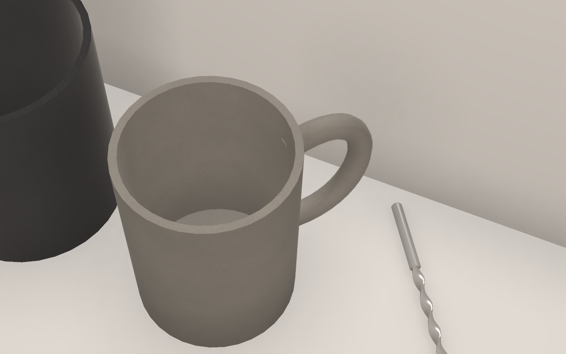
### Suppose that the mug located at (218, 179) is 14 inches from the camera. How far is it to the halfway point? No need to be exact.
That comes to 7 inches.

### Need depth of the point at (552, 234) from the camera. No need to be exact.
Depth: 14 inches.

